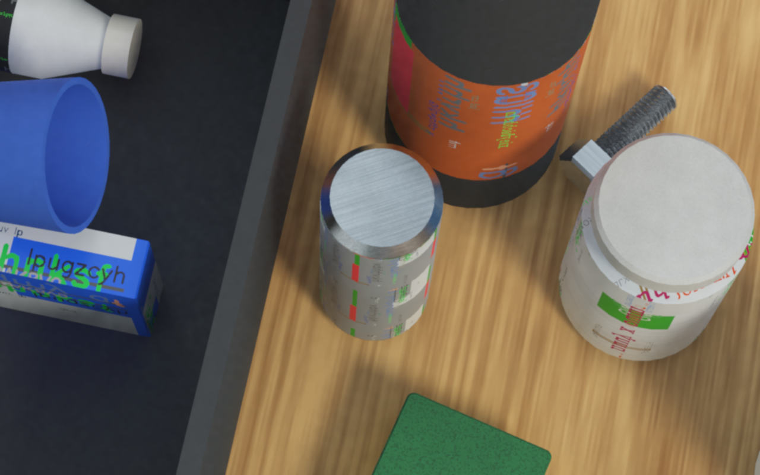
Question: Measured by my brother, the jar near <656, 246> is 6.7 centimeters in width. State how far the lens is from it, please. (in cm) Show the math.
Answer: Actual size: about 6.7 cm (from the question)
Opposite edges: (577, 219), (736, 275)
Size in the image = sqrt((736 - 577)^2 + (275 - 219)^2) = 169 px
Focal length: about 2130 px
Depth = focal length * actual size / size in the image = 2130 * 6.7 / 169 = 84.4 cm
